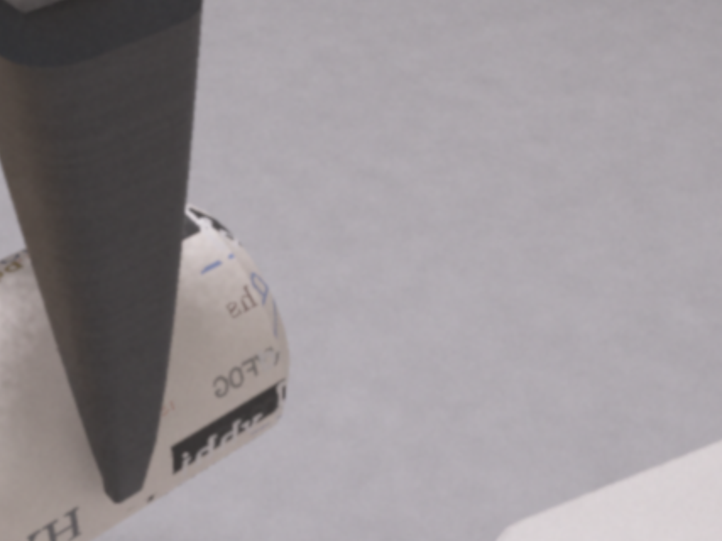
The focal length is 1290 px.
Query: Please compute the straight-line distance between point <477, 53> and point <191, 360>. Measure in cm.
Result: 223.1 cm.
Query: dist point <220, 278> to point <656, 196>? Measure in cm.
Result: 191 cm.
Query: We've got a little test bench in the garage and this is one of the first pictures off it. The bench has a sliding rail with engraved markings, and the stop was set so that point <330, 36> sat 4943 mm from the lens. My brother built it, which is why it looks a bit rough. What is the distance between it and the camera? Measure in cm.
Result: 494.3 cm.
